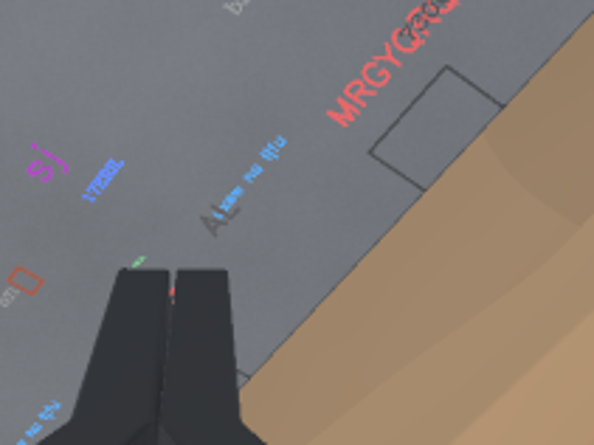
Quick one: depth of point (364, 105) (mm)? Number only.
188

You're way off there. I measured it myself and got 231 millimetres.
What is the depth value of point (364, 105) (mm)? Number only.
231

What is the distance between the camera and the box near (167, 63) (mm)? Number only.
225

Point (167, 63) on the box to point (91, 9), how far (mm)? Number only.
17

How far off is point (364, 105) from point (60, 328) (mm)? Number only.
82

